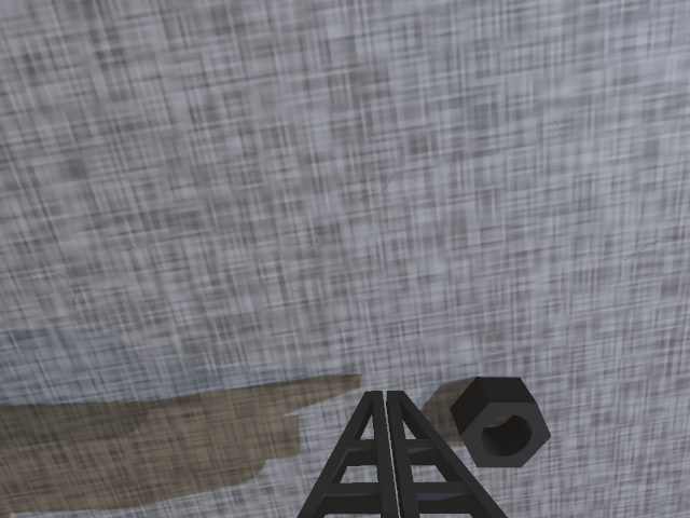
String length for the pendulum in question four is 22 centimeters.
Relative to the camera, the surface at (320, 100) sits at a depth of 9 centimeters.
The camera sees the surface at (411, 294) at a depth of 11 centimeters.
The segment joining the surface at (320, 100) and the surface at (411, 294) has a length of 5 centimeters.
